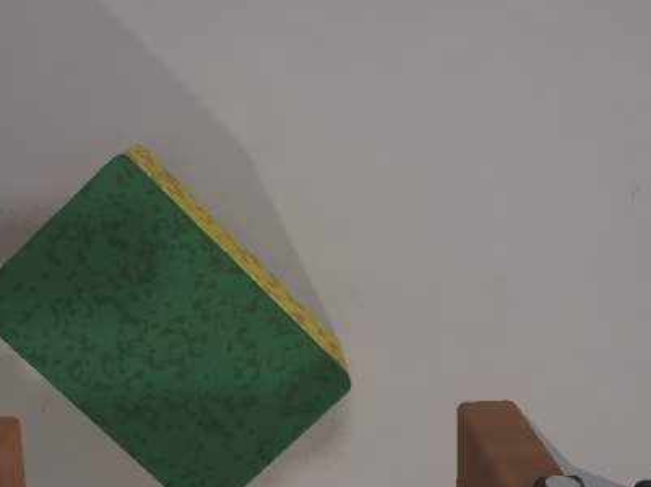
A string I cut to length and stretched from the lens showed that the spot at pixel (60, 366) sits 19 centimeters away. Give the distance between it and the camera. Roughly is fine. 19 centimeters.
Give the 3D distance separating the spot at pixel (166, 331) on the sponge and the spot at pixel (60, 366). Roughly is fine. 3 centimeters.
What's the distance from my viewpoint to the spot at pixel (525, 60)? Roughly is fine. 21 centimeters.
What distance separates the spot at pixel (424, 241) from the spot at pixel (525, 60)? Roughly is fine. 6 centimeters.
